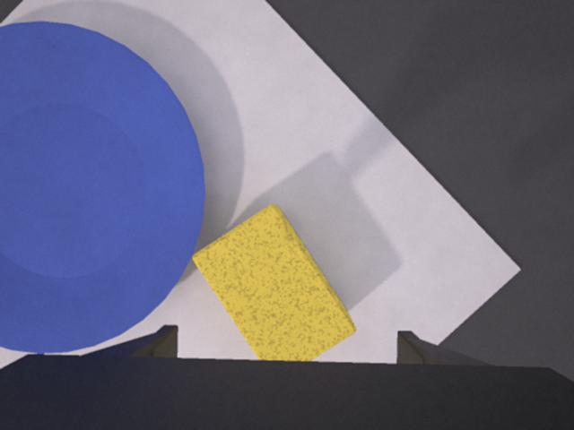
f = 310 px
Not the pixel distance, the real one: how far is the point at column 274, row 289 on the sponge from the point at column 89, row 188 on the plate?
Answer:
~15.4 centimetres.
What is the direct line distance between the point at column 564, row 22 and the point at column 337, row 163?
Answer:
~18.7 centimetres.
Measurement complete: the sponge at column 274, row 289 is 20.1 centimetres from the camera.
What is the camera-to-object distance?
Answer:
20.1 centimetres.
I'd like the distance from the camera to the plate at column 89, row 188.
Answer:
~23.7 centimetres.
